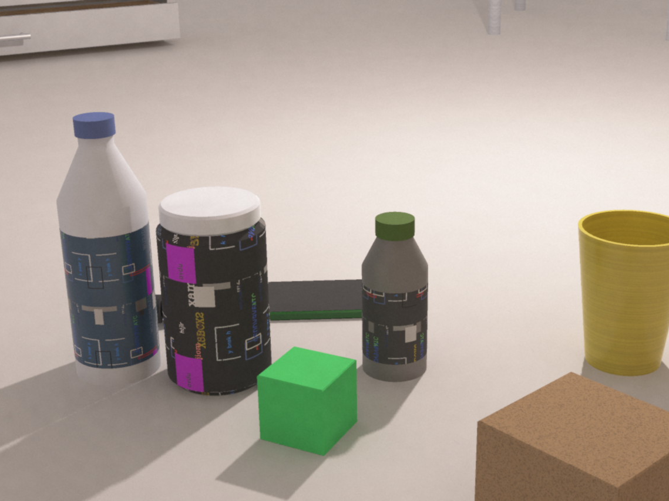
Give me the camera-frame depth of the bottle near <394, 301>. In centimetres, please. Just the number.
78
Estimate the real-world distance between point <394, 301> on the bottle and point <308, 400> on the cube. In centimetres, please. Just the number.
12
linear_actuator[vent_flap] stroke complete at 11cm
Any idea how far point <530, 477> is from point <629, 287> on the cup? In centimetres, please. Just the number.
25
